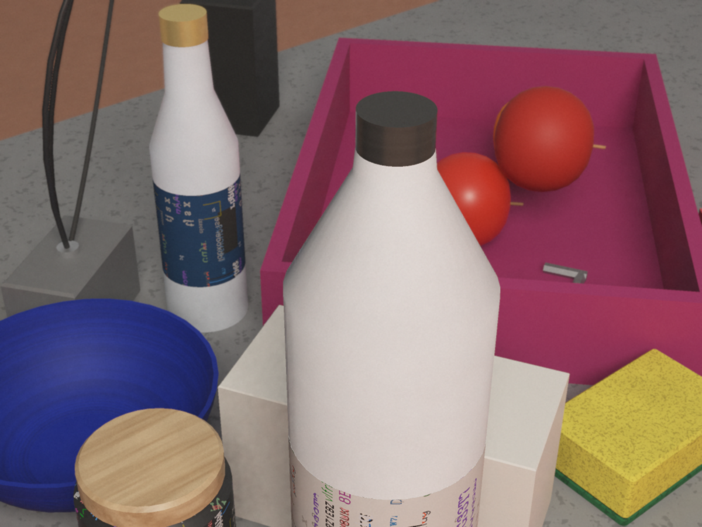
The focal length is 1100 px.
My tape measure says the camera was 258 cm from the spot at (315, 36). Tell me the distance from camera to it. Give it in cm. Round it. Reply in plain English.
258 cm, going by the figure you gave.

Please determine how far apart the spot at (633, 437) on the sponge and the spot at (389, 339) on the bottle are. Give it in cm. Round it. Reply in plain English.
It comes to 21 cm.

